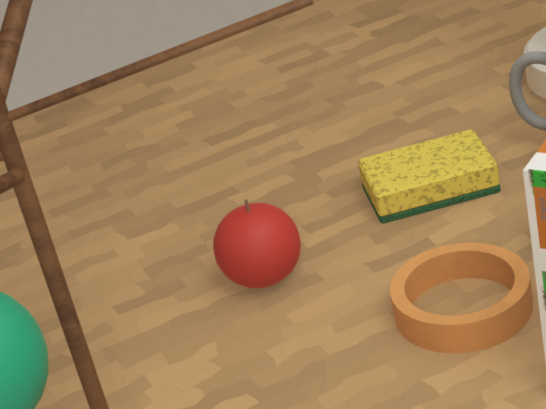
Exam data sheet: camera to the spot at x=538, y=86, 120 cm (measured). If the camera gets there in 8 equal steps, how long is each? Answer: 15 cm
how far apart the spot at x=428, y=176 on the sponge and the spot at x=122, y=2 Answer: 289.7 cm
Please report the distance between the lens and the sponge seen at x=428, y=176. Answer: 107.8 cm
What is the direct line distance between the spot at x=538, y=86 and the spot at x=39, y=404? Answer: 52.8 cm
